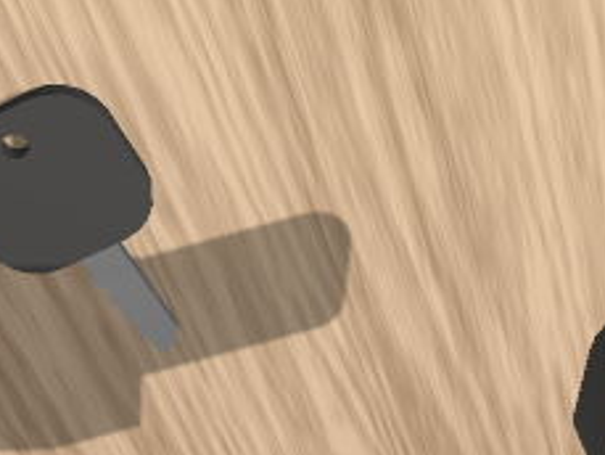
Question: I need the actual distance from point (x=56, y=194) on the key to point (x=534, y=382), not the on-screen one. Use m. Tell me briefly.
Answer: Around 0.092 m, point to point.

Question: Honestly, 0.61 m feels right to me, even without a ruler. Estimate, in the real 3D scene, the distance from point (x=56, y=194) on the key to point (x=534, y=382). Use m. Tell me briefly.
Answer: Around 0.092 m.

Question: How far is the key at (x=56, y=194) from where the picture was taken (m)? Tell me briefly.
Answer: Estimated at 0.162 m.

